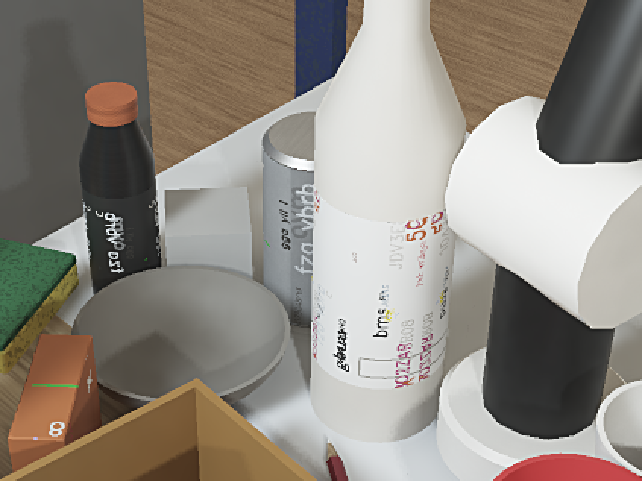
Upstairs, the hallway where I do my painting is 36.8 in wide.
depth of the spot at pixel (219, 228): 32.3 in
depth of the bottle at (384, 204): 25.6 in
